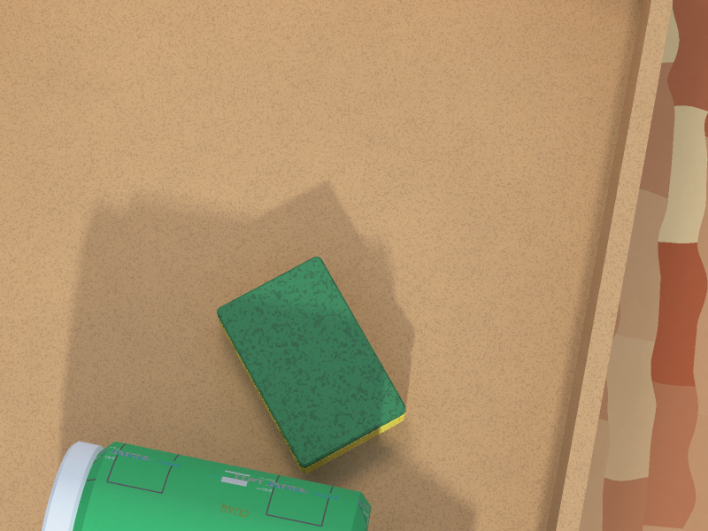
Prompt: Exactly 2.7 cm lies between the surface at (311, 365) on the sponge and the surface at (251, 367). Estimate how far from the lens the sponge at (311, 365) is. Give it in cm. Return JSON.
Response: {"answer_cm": 89}

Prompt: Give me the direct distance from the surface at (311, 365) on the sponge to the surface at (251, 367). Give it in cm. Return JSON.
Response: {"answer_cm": 2.7}

